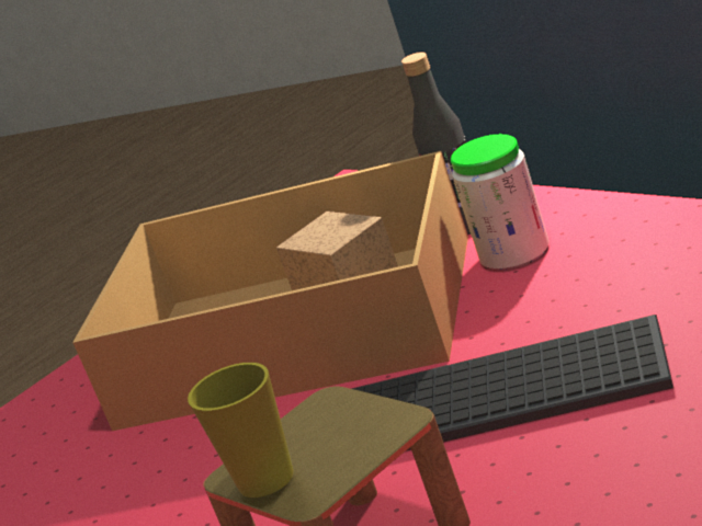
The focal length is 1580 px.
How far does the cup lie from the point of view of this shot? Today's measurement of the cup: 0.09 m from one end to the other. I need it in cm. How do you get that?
Physical size ≈ 9.0 cm (from the question)
Opposite edges: (219, 369), (279, 489)
Apparent size = √((279 − 219)² + (489 − 369)²) = 134 px
Distance = focal length × physical size ÷ apparent size = 1580 × 9.0 ÷ 134 = 106.1 cm
